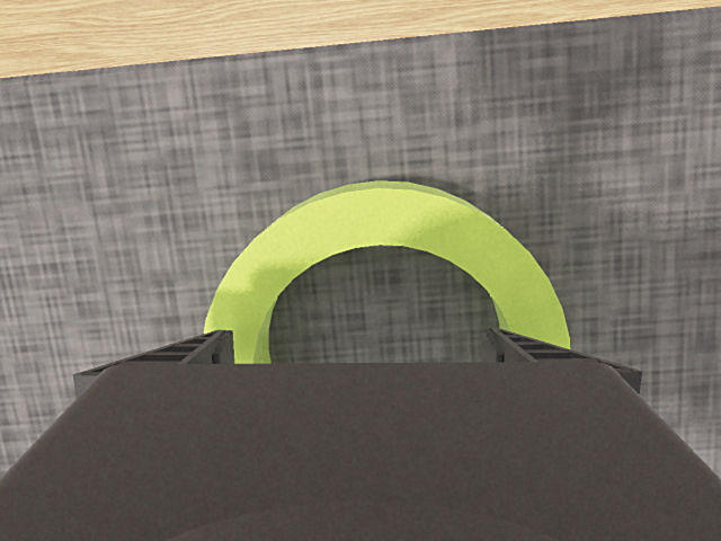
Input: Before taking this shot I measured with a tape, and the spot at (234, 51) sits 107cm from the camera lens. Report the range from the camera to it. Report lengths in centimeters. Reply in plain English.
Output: The distance between the lens and the spot at (234, 51) is 107cm.
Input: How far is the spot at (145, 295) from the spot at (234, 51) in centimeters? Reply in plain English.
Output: The direct distance between the spot at (145, 295) and the spot at (234, 51) works out to 97cm.
